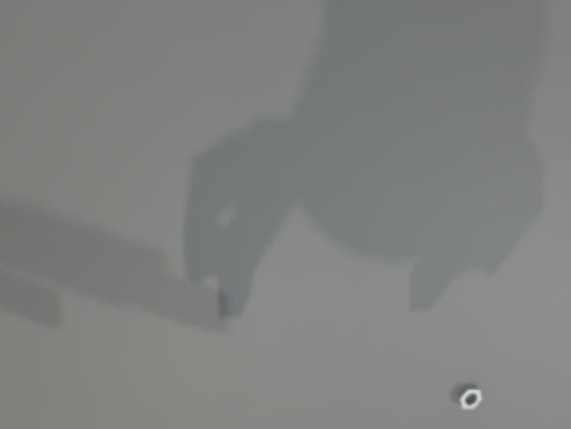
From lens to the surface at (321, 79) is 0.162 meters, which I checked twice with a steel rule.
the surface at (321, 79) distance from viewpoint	0.162 meters.
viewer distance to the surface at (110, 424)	0.172 meters.
